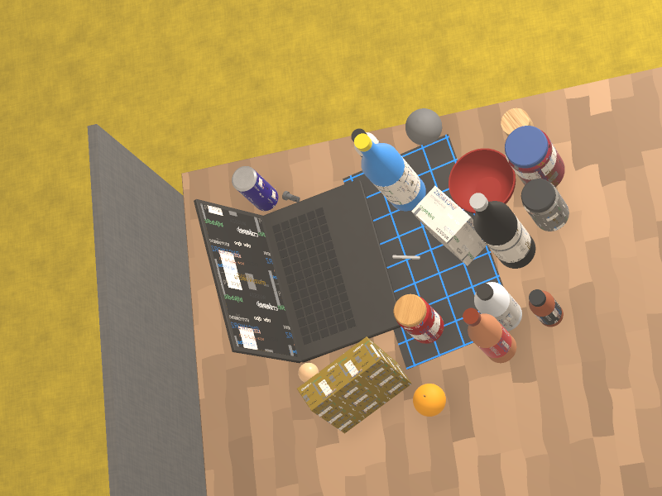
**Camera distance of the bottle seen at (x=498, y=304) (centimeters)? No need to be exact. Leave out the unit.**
367

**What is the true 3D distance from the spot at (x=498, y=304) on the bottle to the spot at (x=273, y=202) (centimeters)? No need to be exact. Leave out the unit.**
58

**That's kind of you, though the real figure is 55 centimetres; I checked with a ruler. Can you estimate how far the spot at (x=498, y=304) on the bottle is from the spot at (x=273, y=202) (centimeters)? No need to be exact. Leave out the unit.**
55

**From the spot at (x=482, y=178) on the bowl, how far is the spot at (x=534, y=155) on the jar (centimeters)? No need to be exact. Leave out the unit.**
19

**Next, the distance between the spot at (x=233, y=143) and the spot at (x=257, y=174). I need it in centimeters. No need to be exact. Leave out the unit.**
117

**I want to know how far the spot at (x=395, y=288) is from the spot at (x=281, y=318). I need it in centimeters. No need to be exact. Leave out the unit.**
22

